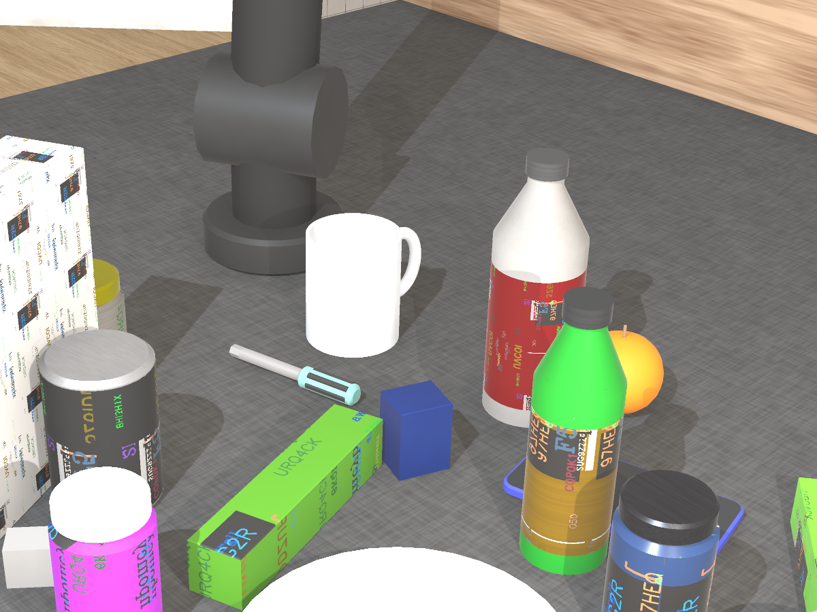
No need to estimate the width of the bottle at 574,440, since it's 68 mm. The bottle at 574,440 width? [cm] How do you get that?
Physical span = 6.8 cm (your figure)
So the width is 6.8 cm.
